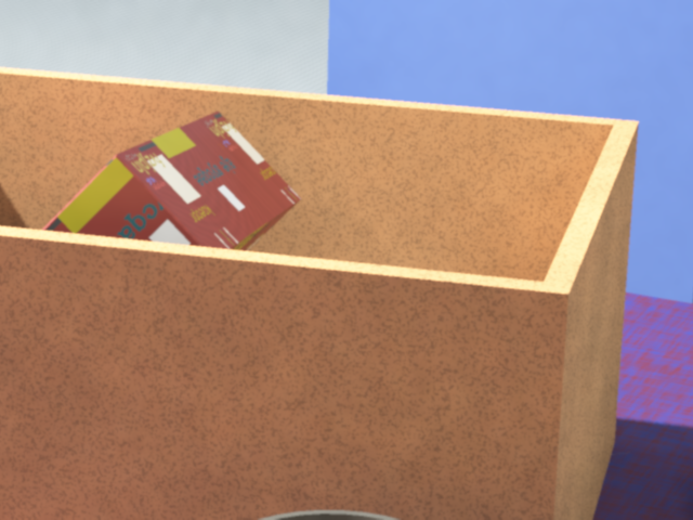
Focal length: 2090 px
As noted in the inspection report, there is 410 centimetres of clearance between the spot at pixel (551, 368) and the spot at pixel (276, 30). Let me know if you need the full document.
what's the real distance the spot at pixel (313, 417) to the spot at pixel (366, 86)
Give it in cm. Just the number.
192.2
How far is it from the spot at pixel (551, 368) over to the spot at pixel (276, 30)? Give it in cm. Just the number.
410
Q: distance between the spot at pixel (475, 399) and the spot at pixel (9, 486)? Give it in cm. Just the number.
20.4
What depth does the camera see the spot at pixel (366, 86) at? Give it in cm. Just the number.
272.6
